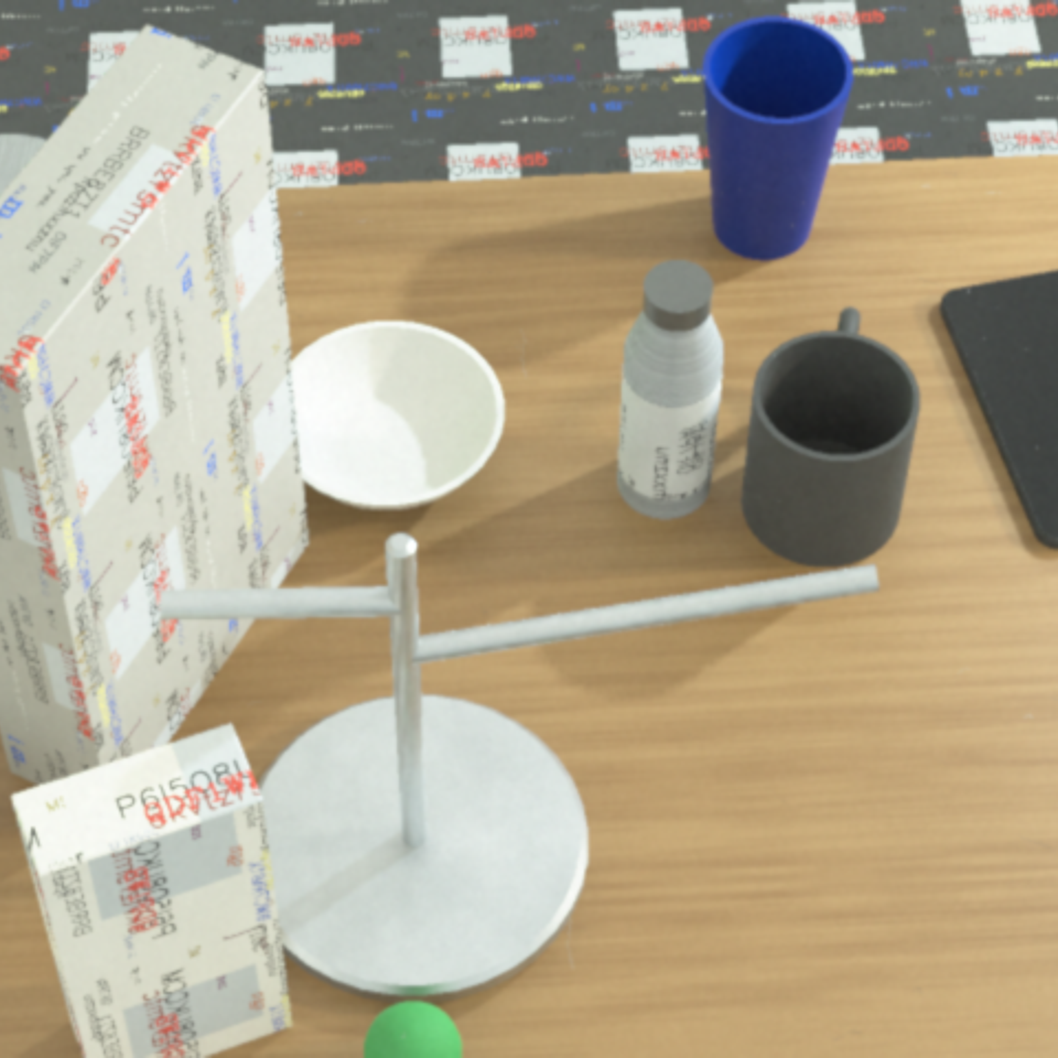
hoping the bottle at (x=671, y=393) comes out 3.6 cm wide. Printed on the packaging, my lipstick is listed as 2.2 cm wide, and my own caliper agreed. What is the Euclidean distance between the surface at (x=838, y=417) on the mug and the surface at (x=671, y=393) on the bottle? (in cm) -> about 11.7 cm
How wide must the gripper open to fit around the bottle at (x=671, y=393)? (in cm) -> about 4.4 cm
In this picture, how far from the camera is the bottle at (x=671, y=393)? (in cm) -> about 127.2 cm
